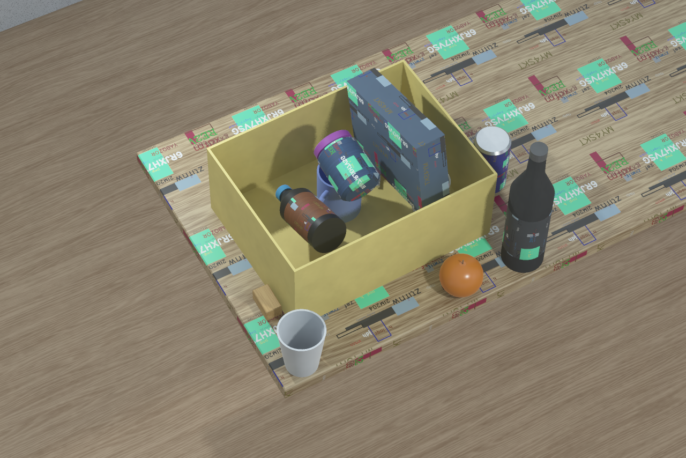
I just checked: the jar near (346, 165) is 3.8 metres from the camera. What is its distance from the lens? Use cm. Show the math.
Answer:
Distance = 380.0 cm (from the question)
There's nothing to calculate: the depth is 380.0 cm.
